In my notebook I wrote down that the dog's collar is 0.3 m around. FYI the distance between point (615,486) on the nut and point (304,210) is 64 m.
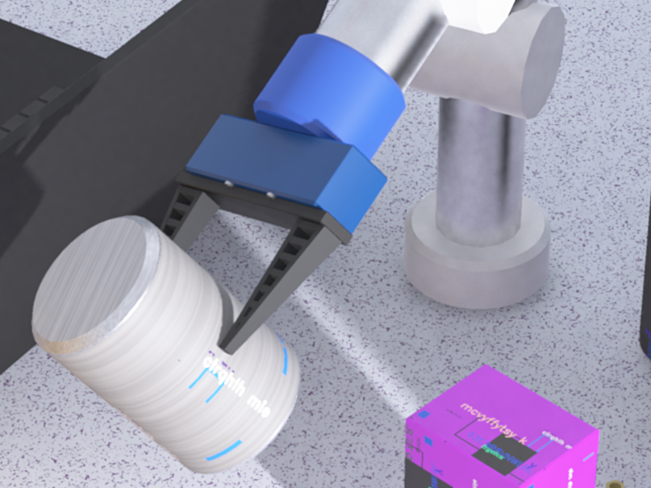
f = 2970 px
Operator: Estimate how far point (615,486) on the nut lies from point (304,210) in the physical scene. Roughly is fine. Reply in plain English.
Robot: That 64 m doesn't fit this picture. I'd estimate 0.3 m.
